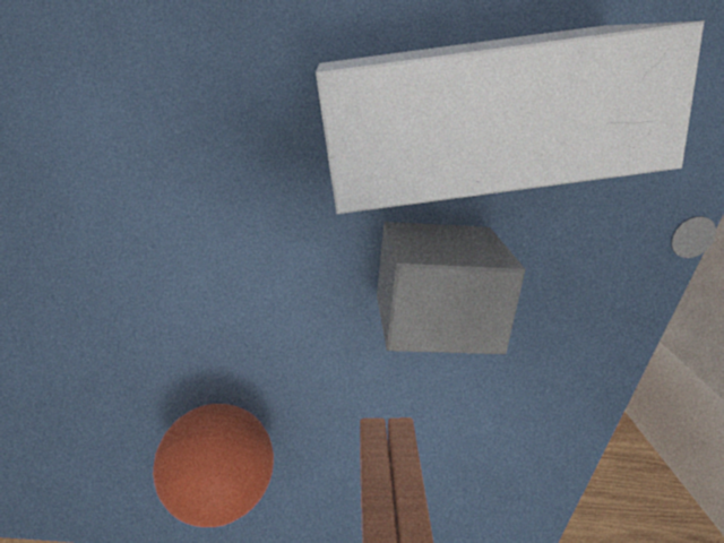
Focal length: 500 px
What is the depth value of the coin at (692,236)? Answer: Its depth is about 28.4 centimetres.
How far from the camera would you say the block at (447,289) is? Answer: About 22.6 centimetres.
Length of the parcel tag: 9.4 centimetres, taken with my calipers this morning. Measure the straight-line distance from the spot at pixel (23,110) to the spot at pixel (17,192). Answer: Somewhere around 4.2 centimetres.
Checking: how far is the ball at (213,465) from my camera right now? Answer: 26.2 centimetres from the camera.
